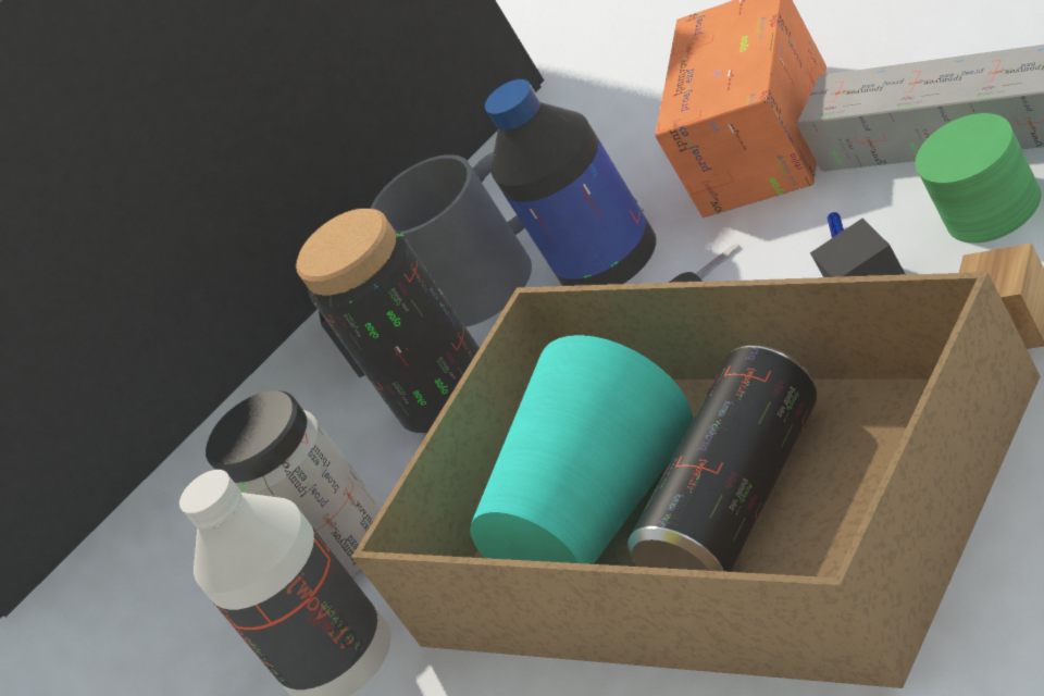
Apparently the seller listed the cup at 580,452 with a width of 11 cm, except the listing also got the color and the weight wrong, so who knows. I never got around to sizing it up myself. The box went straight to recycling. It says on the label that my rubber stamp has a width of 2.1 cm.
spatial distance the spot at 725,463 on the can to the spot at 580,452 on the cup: 8 cm
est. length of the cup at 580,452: 12 cm
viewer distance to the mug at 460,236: 152 cm
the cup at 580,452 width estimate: 8 cm
